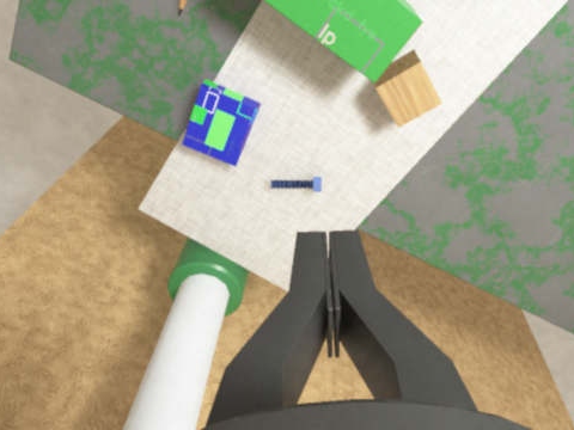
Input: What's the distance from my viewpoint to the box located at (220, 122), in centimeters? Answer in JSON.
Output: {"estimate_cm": 45.2}
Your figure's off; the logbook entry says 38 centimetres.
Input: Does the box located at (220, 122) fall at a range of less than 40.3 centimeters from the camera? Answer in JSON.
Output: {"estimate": true}
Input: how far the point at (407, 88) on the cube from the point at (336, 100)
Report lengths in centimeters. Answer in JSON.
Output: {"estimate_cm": 6.4}
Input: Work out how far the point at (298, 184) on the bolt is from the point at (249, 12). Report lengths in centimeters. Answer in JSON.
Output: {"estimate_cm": 14.2}
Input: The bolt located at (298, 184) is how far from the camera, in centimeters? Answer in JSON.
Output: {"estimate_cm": 41.4}
